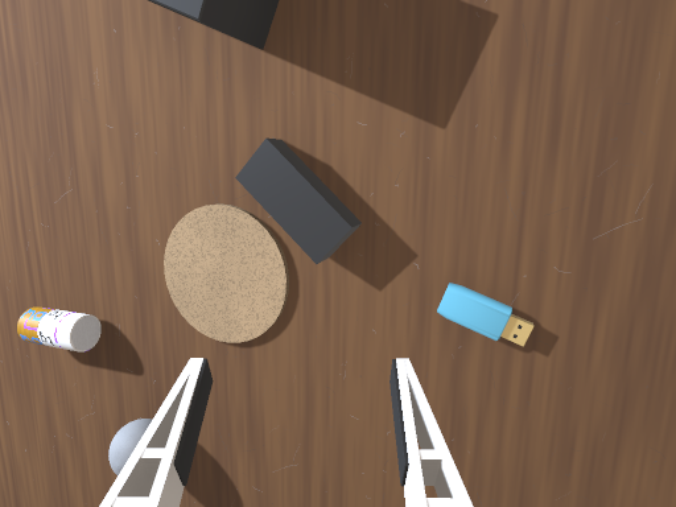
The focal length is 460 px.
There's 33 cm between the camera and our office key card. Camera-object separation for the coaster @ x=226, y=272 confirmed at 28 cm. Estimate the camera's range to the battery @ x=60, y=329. 30.9 cm
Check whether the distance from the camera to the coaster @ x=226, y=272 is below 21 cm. nope
